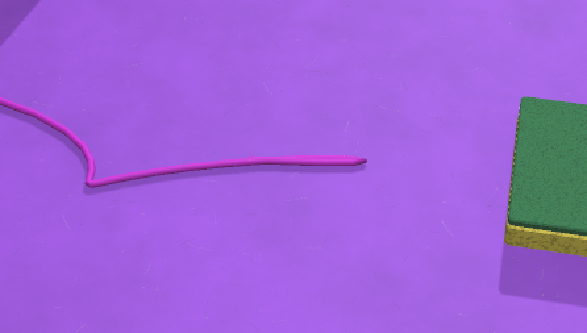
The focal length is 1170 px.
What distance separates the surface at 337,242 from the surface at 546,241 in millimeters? 126mm.
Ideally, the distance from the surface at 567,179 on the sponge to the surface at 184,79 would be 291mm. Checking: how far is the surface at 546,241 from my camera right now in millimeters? 698mm.
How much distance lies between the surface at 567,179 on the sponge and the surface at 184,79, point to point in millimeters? 271mm.
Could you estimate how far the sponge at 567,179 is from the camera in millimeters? 709mm.
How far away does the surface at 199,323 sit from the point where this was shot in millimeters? 681mm.
